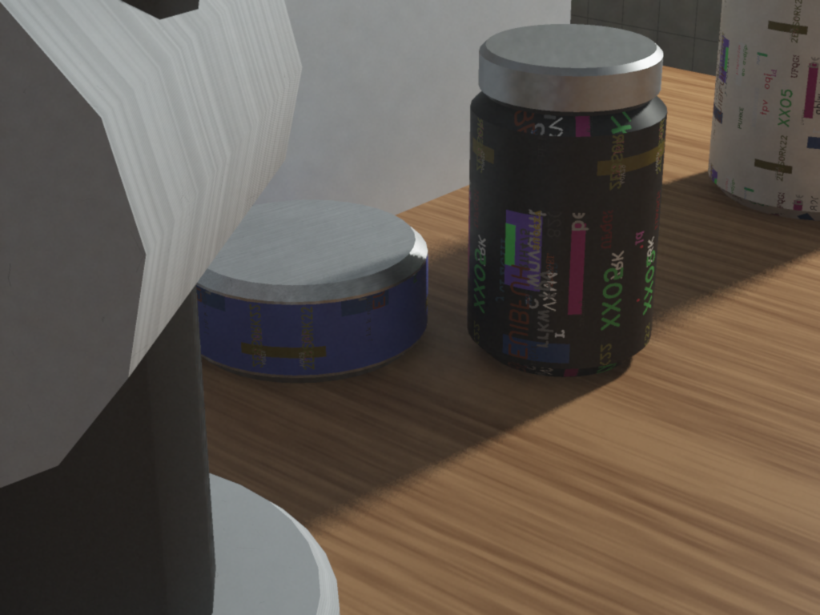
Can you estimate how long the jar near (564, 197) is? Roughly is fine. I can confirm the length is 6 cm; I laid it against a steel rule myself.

6 cm

